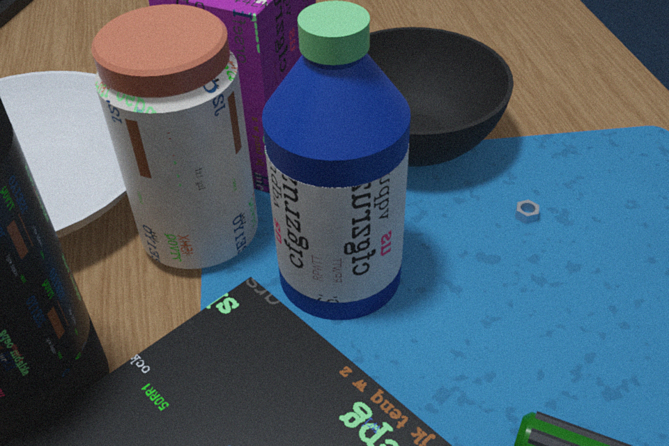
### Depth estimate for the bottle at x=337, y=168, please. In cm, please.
31.8 centimetres.

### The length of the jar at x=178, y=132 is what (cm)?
14.1 centimetres.

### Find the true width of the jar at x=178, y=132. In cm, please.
6.7 centimetres.

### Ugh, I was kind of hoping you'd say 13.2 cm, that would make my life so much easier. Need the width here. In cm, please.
6.7 centimetres.

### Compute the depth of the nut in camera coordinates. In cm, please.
44.6 centimetres.

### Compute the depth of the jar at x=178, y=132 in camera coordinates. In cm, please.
34.7 centimetres.

